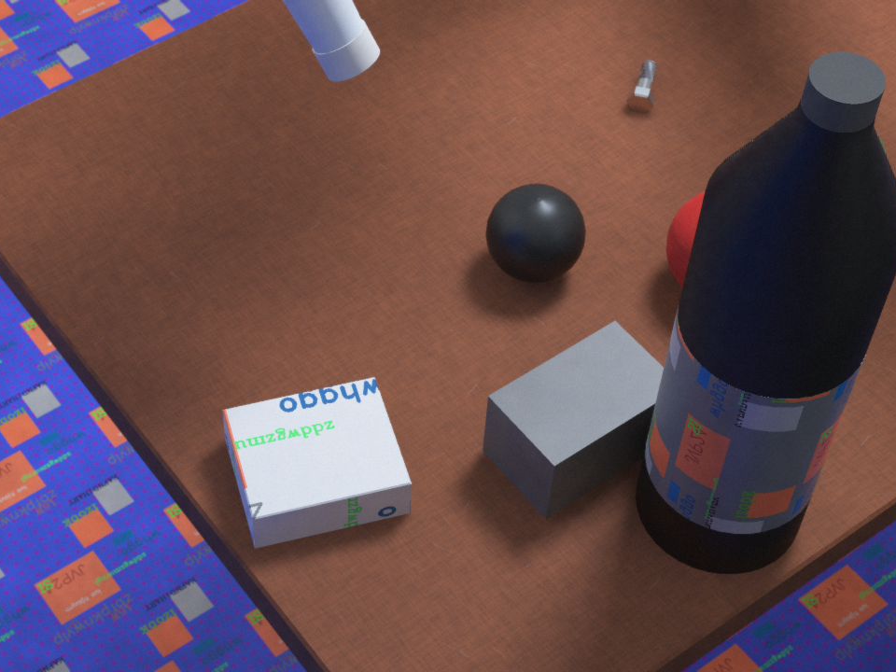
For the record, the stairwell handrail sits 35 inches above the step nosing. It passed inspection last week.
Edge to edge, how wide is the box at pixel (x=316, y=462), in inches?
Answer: 3.5
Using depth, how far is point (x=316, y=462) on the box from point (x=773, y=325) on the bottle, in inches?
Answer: 10.6
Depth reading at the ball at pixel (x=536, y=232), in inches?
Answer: 38.8
